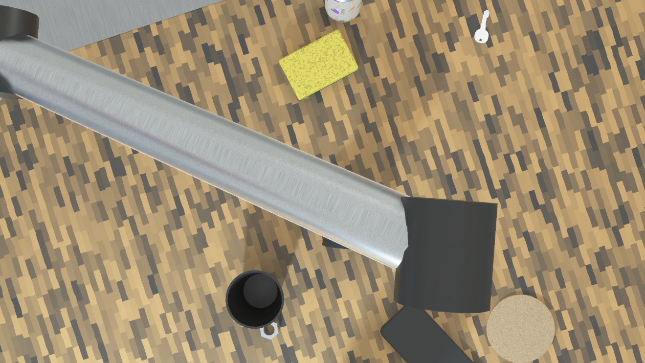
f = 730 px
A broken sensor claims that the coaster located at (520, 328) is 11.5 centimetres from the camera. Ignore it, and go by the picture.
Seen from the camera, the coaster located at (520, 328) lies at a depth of 109.3 centimetres.
